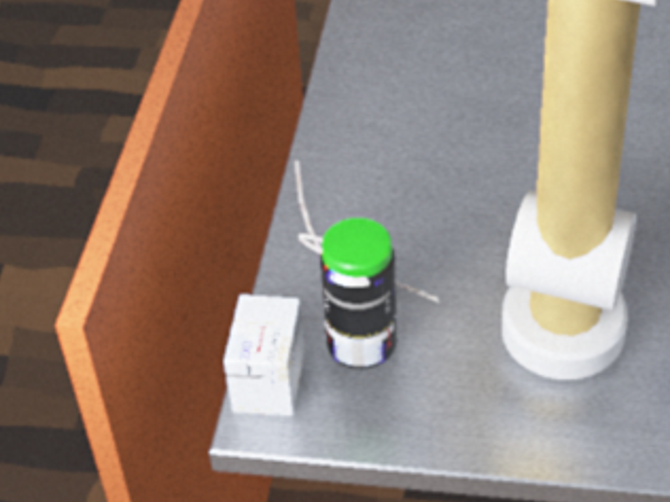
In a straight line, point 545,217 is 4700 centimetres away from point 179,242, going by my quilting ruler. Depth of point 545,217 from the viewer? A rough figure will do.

About 114 centimetres.

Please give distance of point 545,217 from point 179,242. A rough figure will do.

That 4700 centimetres doesn't fit this picture. I'd estimate 39 centimetres.

